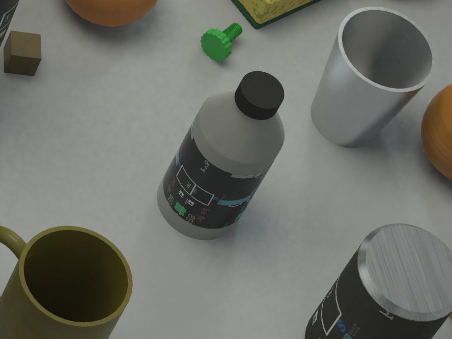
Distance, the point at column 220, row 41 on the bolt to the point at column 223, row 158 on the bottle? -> 0.17 m
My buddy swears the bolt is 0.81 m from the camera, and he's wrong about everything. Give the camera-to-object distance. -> 1.68 m
